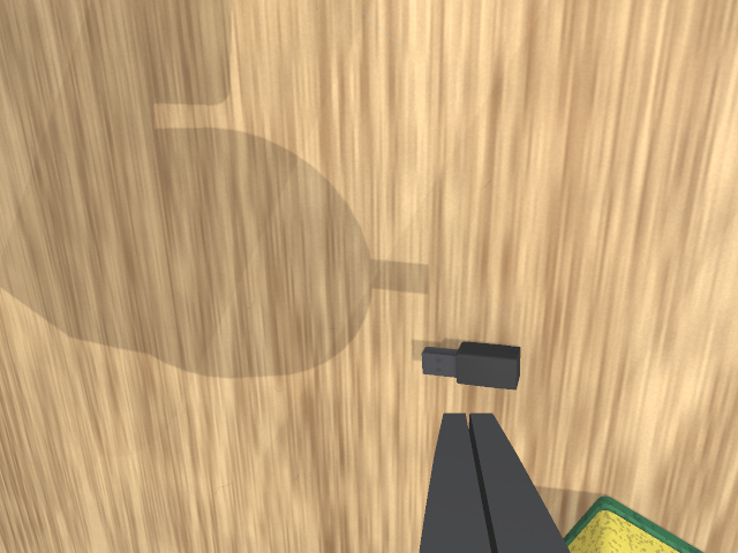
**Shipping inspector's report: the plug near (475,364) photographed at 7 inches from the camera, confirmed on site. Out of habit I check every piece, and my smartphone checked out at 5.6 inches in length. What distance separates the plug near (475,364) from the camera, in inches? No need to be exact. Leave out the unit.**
7

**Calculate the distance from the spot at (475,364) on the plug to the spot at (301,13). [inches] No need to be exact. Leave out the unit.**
5

